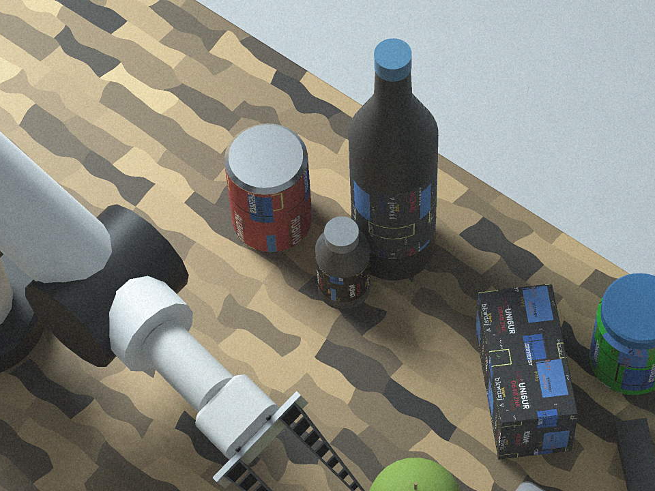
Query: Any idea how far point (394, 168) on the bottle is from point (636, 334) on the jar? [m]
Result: About 0.25 m
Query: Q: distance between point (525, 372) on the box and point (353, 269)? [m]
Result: About 0.18 m
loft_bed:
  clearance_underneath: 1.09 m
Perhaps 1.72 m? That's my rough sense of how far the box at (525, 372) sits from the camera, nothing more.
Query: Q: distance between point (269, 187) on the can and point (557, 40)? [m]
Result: About 1.17 m
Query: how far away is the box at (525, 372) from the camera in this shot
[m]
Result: About 1.71 m
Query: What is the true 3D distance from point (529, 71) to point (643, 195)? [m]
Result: About 0.25 m
